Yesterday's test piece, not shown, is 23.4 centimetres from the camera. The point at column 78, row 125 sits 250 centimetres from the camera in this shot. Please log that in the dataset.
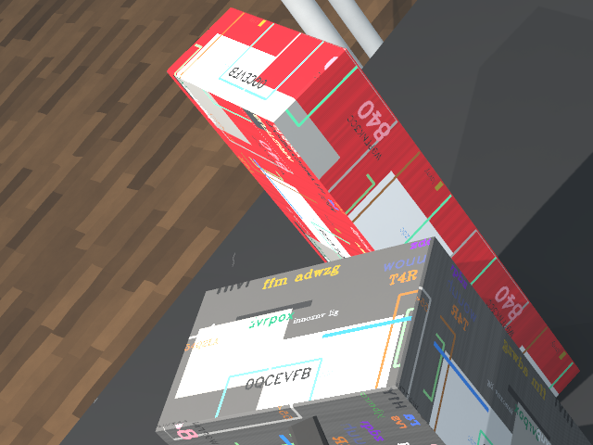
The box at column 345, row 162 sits 53.3 centimetres from the camera.
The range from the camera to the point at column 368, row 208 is 54.4 centimetres.
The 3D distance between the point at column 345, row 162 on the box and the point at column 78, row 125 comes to 200.9 centimetres.
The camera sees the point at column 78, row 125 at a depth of 250 centimetres.
